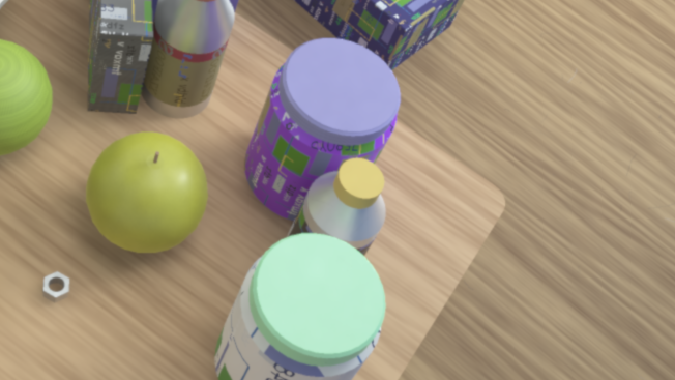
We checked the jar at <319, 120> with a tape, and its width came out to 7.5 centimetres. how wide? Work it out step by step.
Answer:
True span ≈ 7.5 cm (your figure)
There's nothing to calculate: the width is 7.5 cm.
